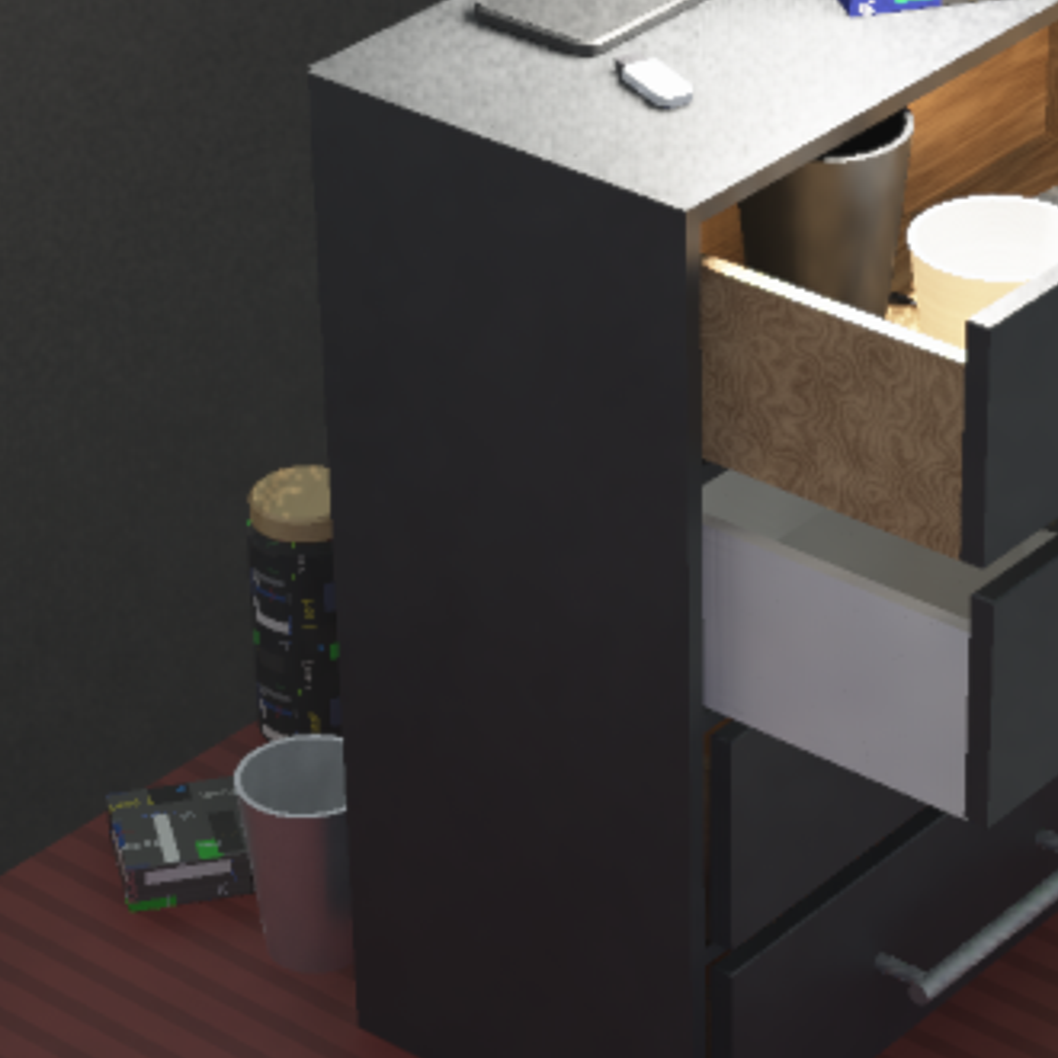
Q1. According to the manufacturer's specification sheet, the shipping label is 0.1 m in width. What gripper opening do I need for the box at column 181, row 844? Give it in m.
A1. 0.06 m

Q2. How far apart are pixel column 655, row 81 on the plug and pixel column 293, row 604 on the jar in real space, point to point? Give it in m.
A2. 0.52 m

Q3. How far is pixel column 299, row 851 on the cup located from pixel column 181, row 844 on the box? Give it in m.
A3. 0.12 m

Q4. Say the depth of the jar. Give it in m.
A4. 2.38 m

